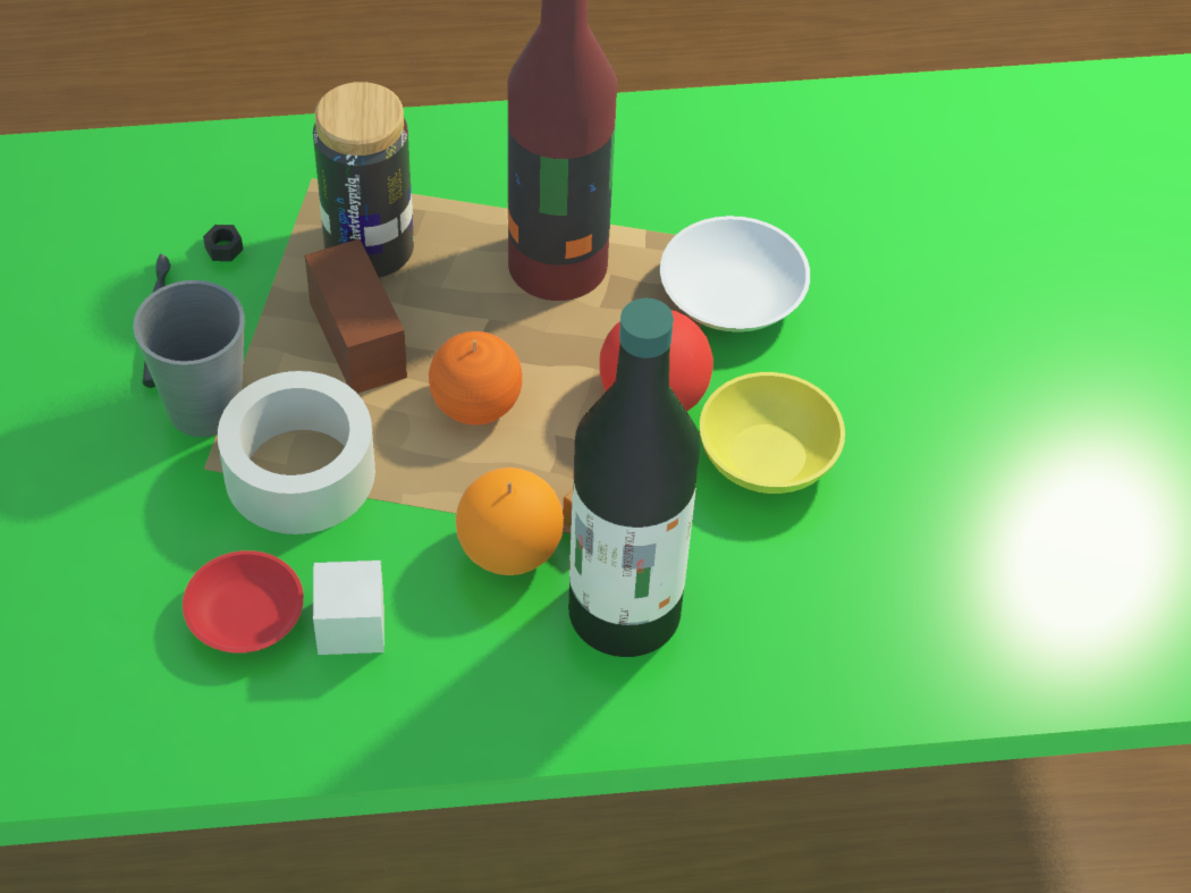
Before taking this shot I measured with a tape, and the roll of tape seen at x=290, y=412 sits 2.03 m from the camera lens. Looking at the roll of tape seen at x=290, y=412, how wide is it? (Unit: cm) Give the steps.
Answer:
Distance ~ 203.0 cm (from the question)
Opposite edges: (221, 461), (372, 444)
Size in pixels = sqrt((372 - 221)**2 + (461 - 444)**2) = 152 px
Focal length ~ 2160 px
Real size = distance * size in pixels / focal length = 203.0 * 152 / 2160 = 14.3 cm
